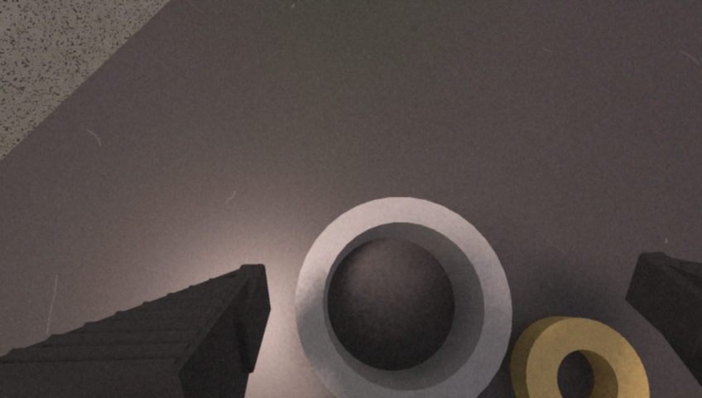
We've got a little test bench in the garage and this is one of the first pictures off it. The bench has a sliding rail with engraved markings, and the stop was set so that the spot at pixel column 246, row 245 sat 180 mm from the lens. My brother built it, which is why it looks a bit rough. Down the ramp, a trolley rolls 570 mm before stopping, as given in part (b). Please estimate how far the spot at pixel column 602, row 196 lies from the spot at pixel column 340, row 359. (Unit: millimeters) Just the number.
157
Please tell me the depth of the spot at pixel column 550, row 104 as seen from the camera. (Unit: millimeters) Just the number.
203
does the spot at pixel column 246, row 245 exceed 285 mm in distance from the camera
no
